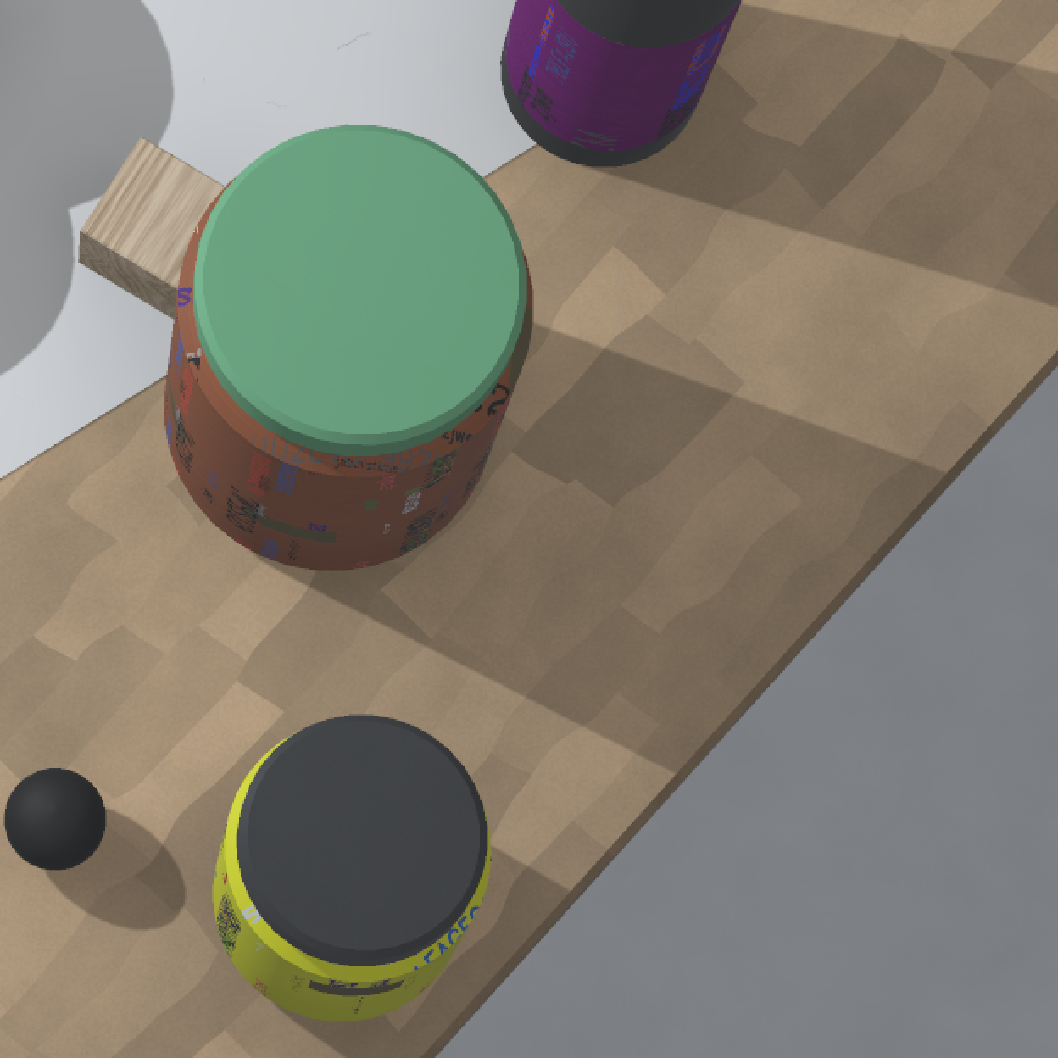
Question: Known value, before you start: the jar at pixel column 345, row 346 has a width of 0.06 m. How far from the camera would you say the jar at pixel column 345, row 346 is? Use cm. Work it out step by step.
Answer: Actual size ≈ 6.0 cm (given)
Opposite edges: (174, 319), (517, 376)
Size in the image = √((517 − 174)² + (376 − 319)²) = 348 px
Focal length ≈ 5300 px
Distance from the camera = focal length × actual size / size in the image = 5300 × 6.0 / 348 = 91.4 cm
